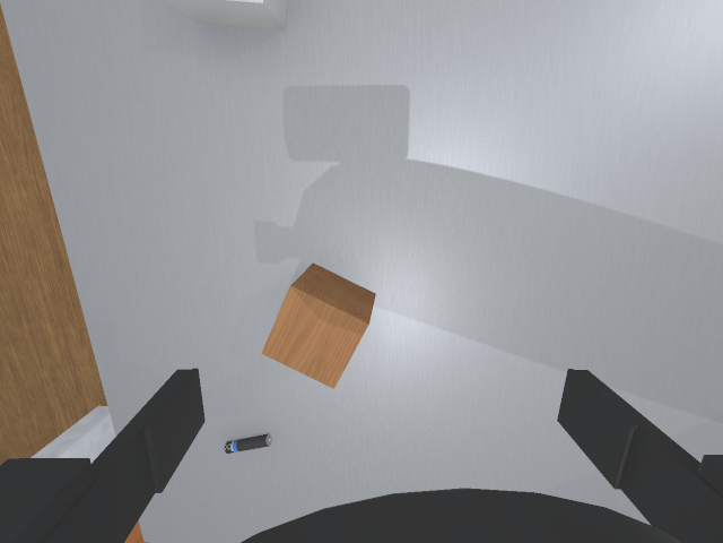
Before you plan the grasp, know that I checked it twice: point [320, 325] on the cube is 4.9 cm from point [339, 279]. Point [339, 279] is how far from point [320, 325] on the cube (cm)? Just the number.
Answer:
4.9
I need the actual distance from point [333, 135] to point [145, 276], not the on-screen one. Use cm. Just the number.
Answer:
19.7
